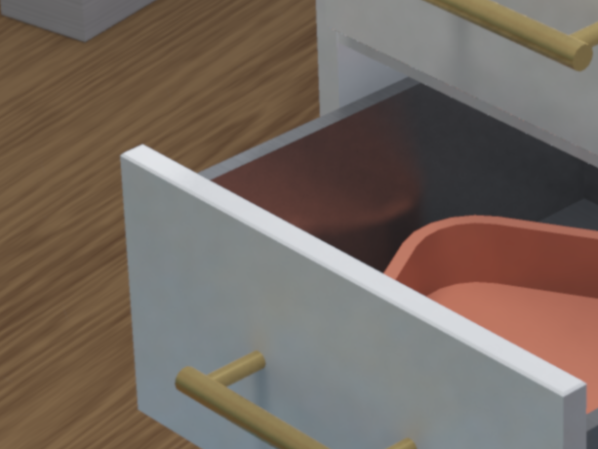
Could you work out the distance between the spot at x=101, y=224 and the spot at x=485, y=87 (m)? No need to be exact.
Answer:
1.8
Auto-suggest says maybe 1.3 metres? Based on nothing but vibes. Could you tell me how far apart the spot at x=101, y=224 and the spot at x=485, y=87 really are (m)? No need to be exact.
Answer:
1.8
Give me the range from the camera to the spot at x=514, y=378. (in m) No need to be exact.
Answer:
1.3
